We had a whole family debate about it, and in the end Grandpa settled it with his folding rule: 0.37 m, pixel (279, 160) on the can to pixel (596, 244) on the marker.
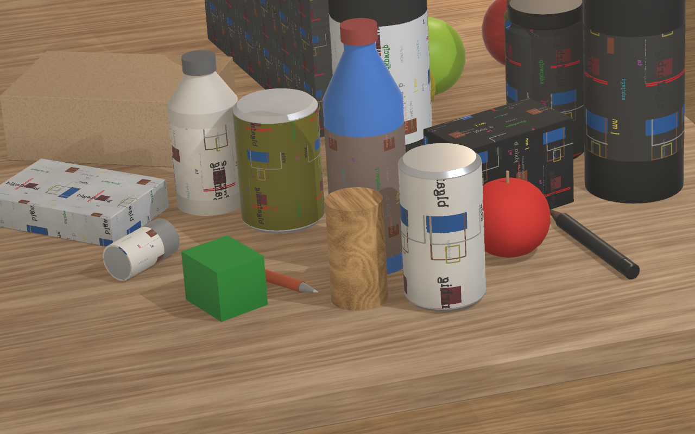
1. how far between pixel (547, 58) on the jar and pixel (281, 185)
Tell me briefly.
Straight line: 0.36 m.
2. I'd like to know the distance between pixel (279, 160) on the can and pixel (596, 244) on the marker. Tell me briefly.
It comes to 0.37 m.
